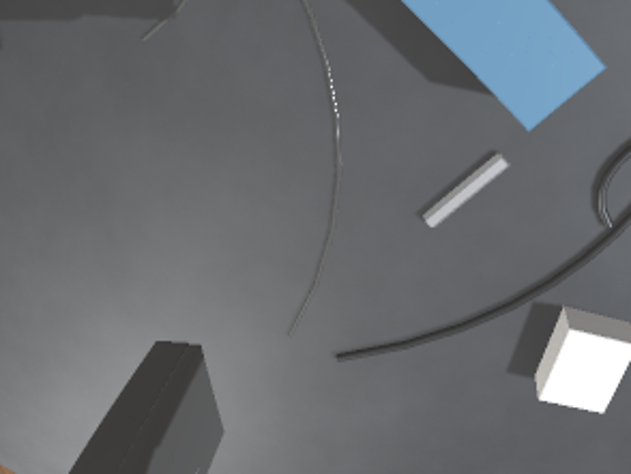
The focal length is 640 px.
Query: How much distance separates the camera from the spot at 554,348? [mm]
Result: Around 366 mm.
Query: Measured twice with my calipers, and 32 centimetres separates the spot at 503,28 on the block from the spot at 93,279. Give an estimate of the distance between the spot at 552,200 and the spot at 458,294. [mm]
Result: Around 84 mm.
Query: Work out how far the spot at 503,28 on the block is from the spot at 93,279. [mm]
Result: 320 mm.
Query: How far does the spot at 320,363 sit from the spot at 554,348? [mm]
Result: Around 157 mm.
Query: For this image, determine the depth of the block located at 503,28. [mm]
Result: Around 260 mm.
